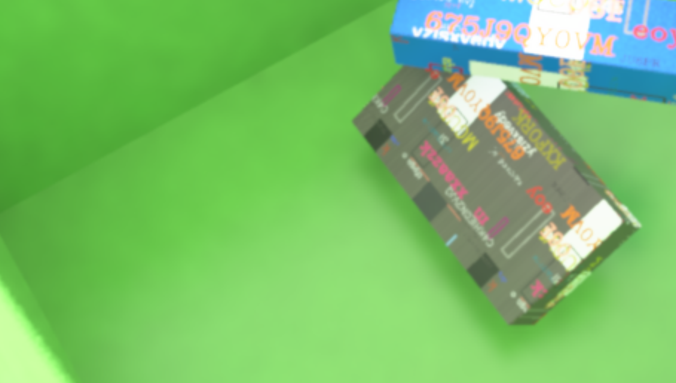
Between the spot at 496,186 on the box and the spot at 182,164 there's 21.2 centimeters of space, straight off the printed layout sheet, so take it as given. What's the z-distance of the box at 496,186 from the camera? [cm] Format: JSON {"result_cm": 59.1}
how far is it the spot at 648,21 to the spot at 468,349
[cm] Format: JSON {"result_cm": 21.4}
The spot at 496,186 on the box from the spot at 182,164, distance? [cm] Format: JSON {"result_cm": 21.2}
